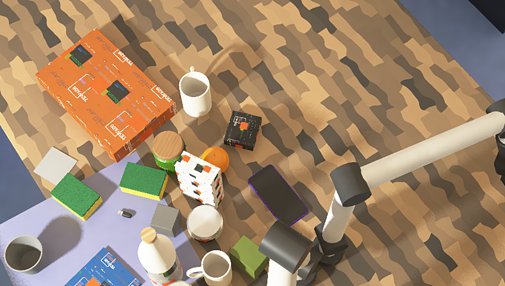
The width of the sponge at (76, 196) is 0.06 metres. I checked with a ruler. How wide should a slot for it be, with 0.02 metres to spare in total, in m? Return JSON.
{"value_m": 0.08}
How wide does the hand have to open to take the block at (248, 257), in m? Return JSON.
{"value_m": 0.07}
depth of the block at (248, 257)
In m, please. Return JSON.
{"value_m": 1.42}
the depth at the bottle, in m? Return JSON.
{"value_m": 1.3}
